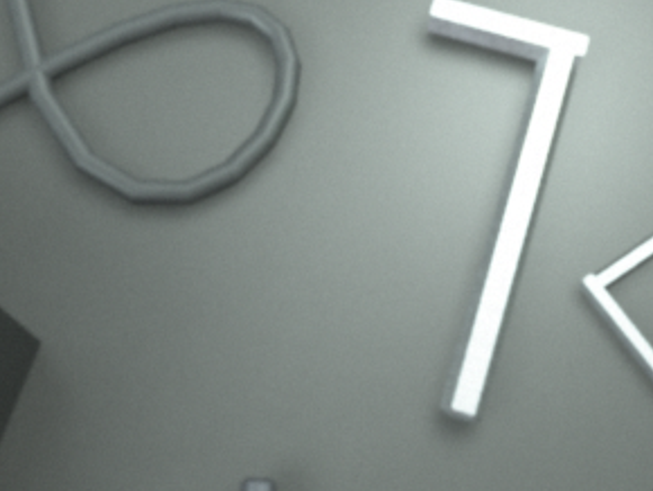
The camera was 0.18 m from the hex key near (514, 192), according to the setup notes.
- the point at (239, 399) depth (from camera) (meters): 0.176
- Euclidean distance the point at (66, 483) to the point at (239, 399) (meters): 0.031
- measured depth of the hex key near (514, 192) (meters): 0.18
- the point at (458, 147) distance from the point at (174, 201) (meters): 0.051
